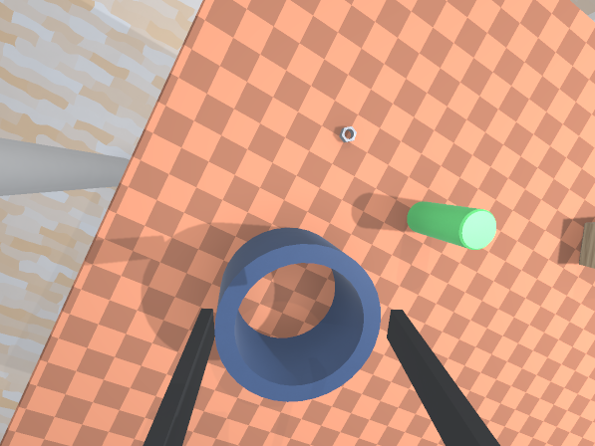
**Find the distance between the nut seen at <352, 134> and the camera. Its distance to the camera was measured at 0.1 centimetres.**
About 19 centimetres, going by the photo. Is 0.1 centimetres a typo?

